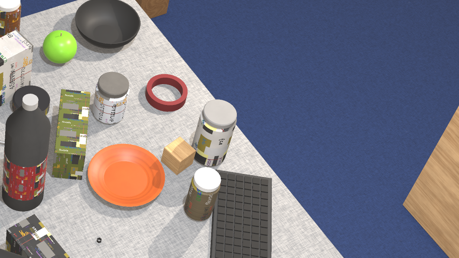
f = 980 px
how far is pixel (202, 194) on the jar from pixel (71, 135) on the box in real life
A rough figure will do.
Estimated: 0.3 meters.
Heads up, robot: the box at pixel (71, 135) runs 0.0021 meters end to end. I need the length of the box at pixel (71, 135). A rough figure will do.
Roughly 0.2 meters. The 0.0021 meters figure must have the wrong number or unit.
